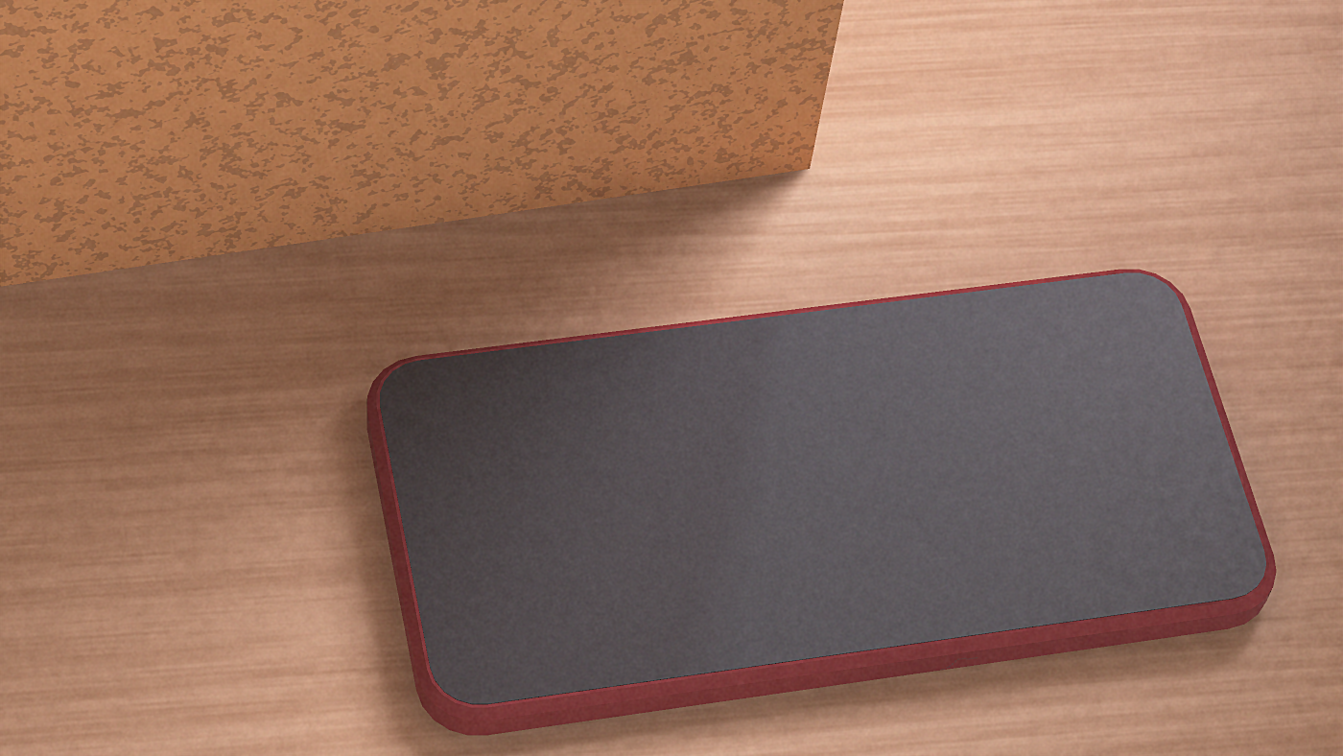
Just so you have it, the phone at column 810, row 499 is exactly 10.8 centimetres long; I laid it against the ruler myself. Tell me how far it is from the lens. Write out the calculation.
Actual size = 10.8 cm (your figure)
Endpoints: (390, 554), (1232, 434)
Apparent size = √((1232 - 390)² + (554 - 434)²) = 851 px
Focal length ≈ 3590 px
Distance = focal length × actual size / apparent size = 3590 × 10.8 / 851 = 45.6 cm
